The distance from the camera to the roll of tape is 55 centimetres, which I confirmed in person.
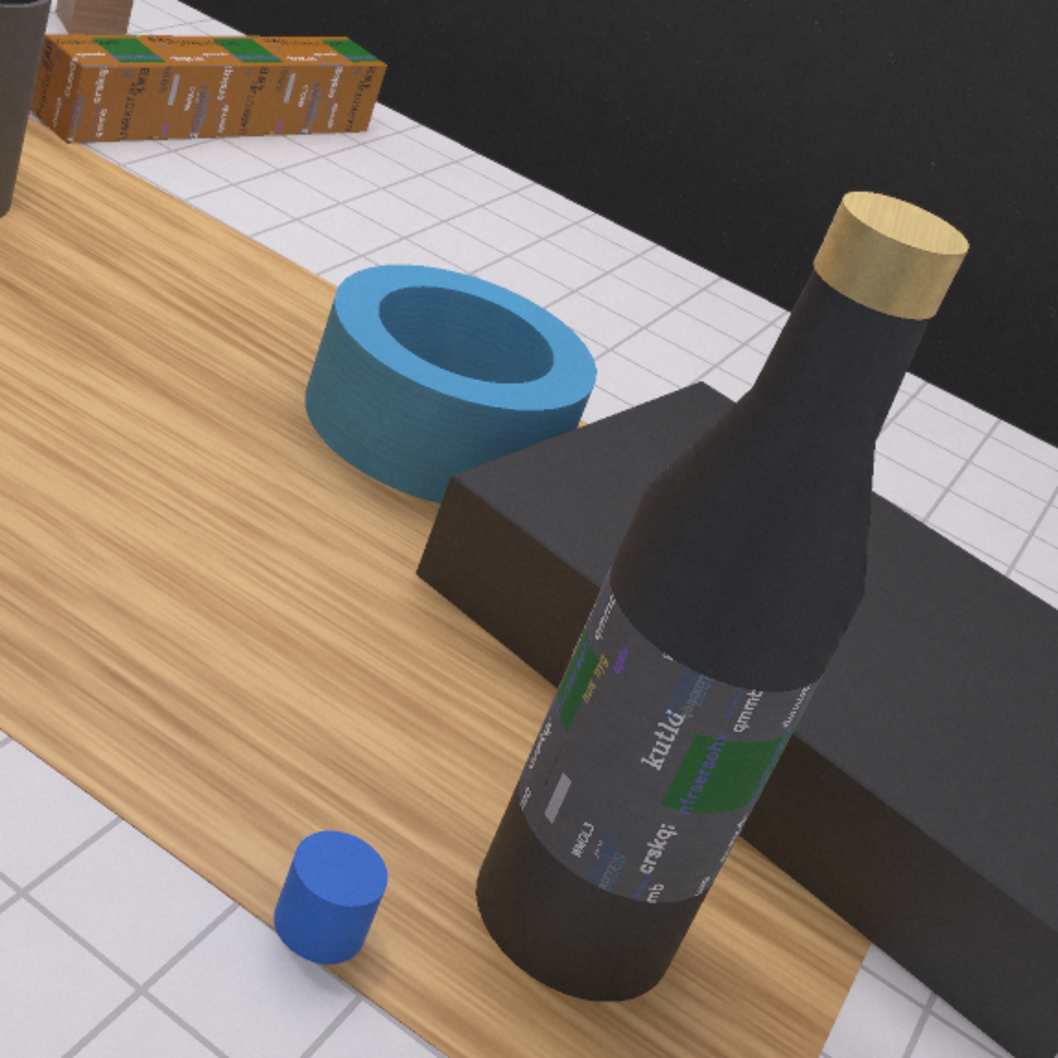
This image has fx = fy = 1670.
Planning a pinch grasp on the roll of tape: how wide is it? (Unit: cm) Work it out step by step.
Distance ~ 55.0 cm (as stated)
Edges: (320, 345), (570, 428)
Apparent span = sqrt((570 - 320)**2 + (428 - 345)**2) = 263 px
True span = distance * apparent span / focal length = 55.0 * 263 / 1670 = 8.7 cm
